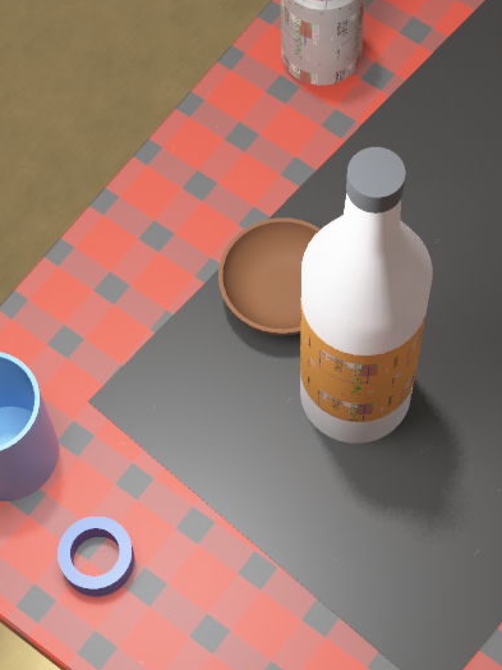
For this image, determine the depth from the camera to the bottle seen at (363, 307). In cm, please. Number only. 90.1
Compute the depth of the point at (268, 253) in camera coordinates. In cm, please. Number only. 113.4
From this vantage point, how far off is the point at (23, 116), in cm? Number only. 225.2
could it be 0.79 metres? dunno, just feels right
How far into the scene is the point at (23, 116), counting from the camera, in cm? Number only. 225.2
